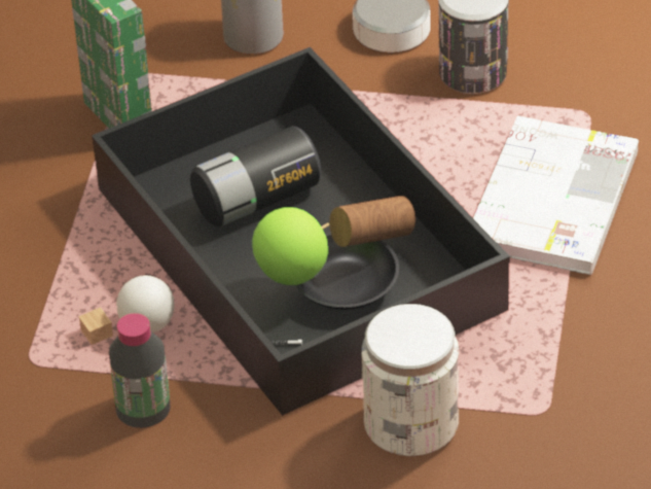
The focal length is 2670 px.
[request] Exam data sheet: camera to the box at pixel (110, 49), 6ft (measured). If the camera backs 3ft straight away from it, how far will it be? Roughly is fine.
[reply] It works out to 9ft.
